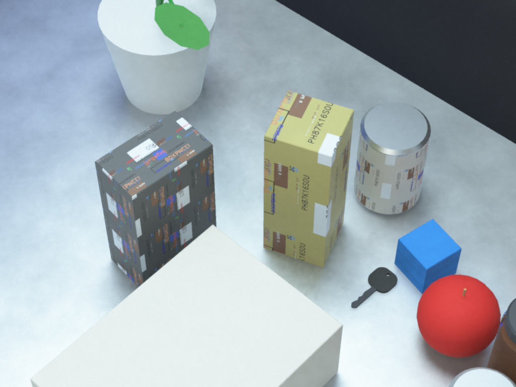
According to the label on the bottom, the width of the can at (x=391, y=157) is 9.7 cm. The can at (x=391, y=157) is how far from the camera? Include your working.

Actual size ≈ 9.7 cm (your figure)
Endpoints: (357, 152), (425, 163)
Size in pixels = √((425 - 357)² + (163 - 152)²) = 69 px
Focal length ≈ 1200 px
Distance from the camera = focal length · actual size / size in pixels = 1200 · 9.7 / 69 = 168.7 cm
